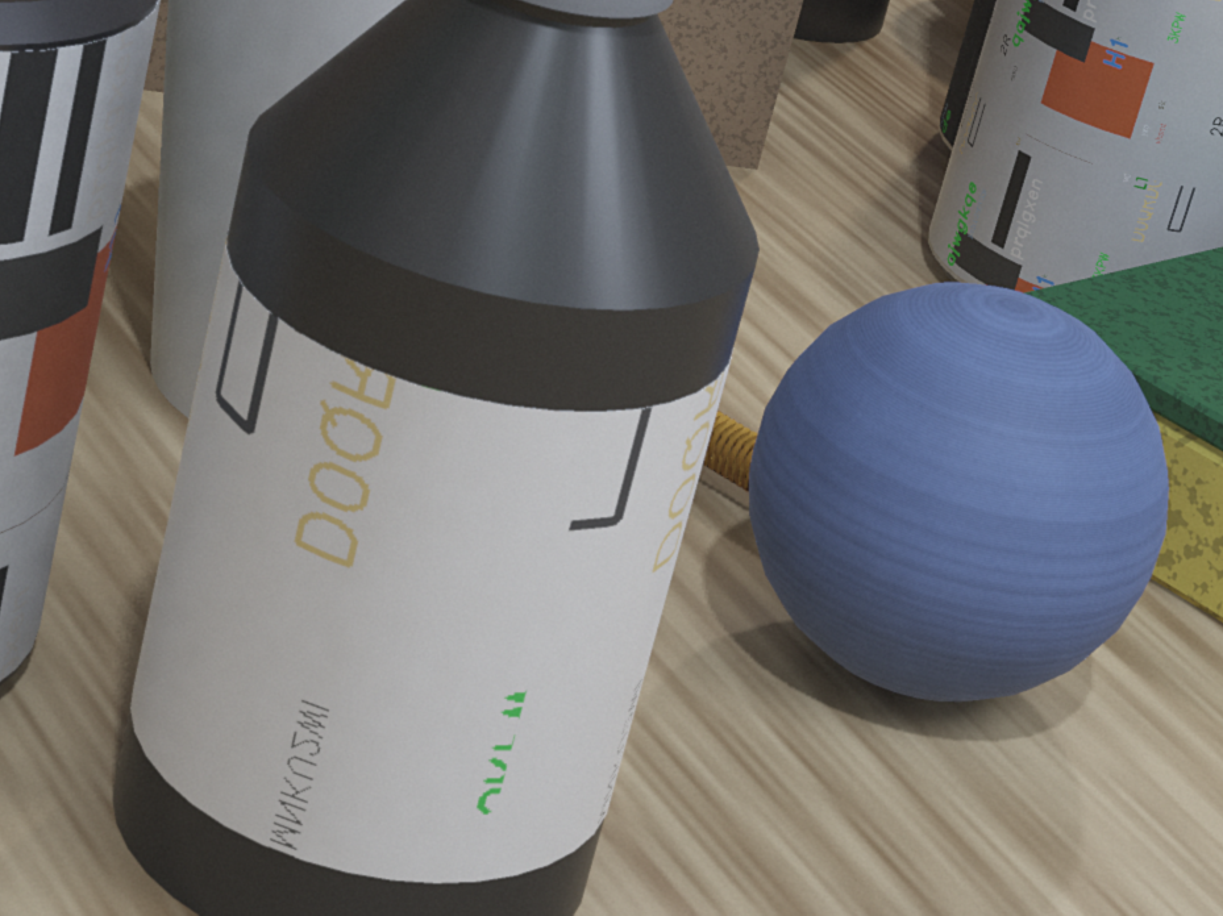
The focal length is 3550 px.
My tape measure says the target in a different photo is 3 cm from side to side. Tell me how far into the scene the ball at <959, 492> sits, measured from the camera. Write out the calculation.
Physical span ≈ 6.5 cm
Endpoints: (811, 344), (1106, 639)
Span in the image = √((1106 - 811)² + (639 - 344)²) = 417 px
Depth = focal length × physical span / span in the image = 3550 × 6.5 / 417 = 55.3 cm
